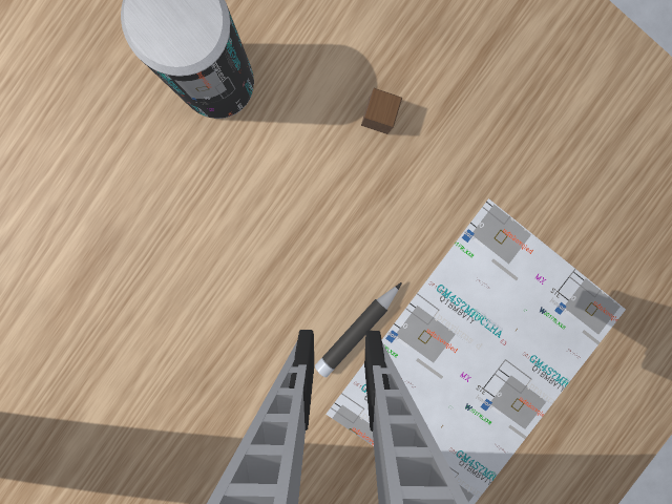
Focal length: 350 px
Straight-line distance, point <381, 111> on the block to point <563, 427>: 16 inches.
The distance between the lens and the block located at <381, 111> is 13 inches.
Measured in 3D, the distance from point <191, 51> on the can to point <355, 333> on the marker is 11 inches.
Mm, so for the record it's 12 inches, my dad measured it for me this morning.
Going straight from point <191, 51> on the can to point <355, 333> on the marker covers 12 inches.
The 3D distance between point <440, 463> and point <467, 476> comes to 17 inches.
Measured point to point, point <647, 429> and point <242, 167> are 24 inches apart.
